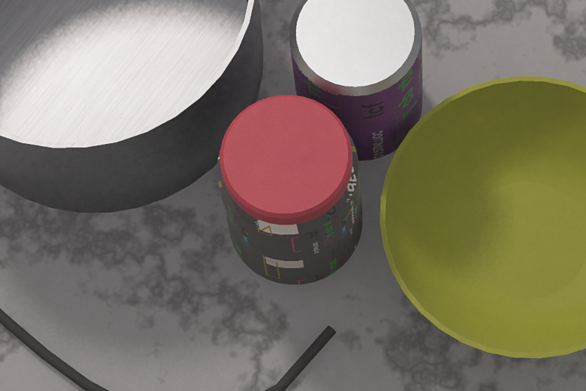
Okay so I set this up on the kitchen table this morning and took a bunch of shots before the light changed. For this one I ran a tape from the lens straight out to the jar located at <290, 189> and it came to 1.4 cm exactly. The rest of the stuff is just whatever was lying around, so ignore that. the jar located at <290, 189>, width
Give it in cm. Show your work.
1.4 cm can't be right, so I'll go by the picture.
Distance from the camera ≈ 137.9 cm
Endpoints: (223, 203), (358, 176)
Apparent size = √((358 - 223)² + (203 - 176)²) = 138 px
Focal length ≈ 2520 px
Real size = distance from the camera × apparent size / focal length = 137.9 × 138 / 2520 = 7.6 cm
